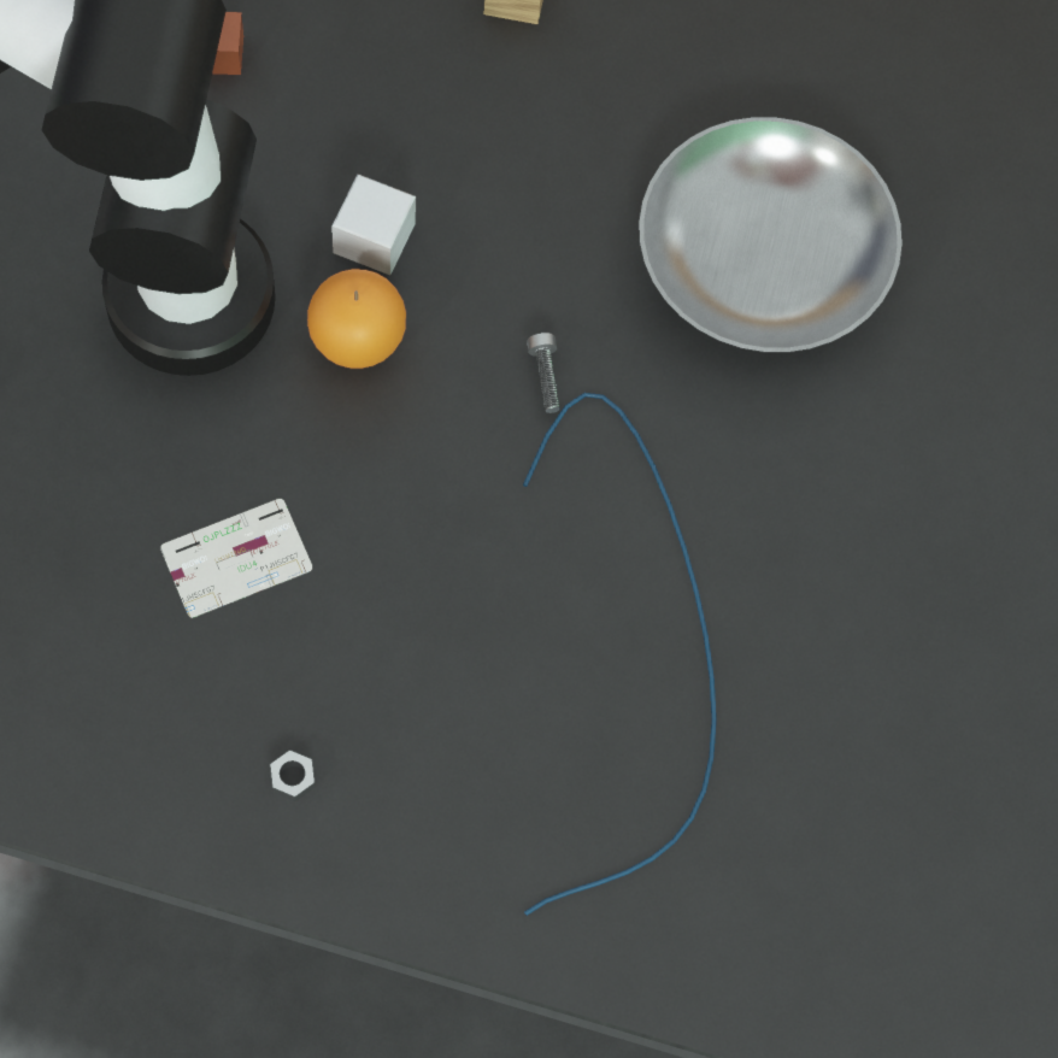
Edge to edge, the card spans 0.05 meters.
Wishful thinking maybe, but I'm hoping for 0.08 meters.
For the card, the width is 0.05 meters.
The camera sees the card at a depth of 1.64 meters.
